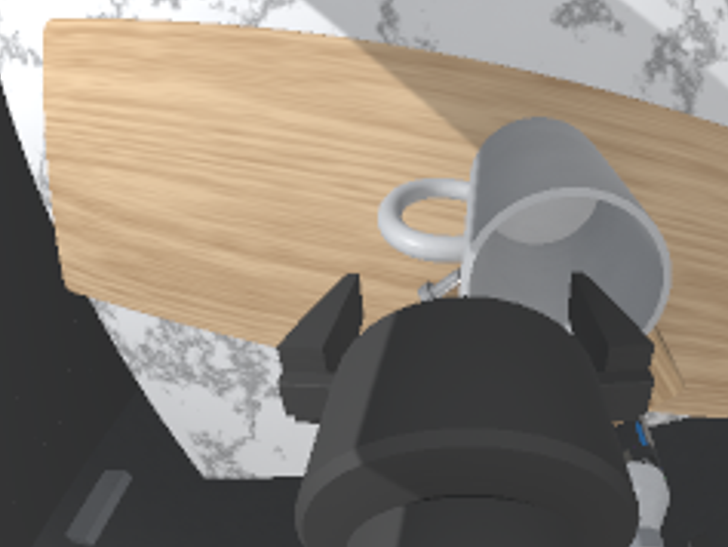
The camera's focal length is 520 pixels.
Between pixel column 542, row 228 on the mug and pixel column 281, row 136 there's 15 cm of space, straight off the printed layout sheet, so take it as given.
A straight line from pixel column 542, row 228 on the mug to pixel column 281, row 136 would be 15 cm long.
